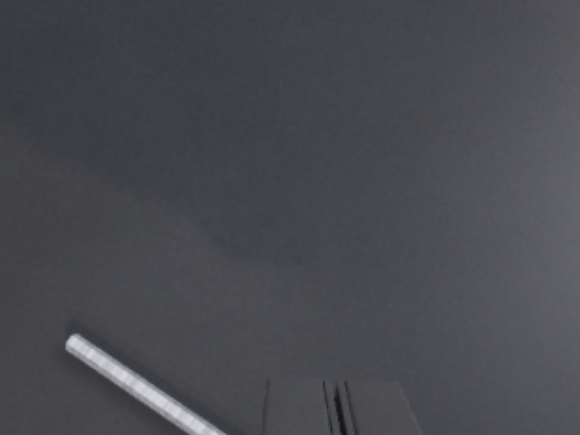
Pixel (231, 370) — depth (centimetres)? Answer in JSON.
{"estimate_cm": 15.6}
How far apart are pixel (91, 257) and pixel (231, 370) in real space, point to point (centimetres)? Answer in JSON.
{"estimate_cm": 4}
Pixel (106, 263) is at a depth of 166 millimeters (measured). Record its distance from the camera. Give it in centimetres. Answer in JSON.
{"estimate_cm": 16.6}
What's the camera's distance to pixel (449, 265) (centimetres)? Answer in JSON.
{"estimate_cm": 16.6}
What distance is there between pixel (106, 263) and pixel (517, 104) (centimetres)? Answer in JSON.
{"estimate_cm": 10}
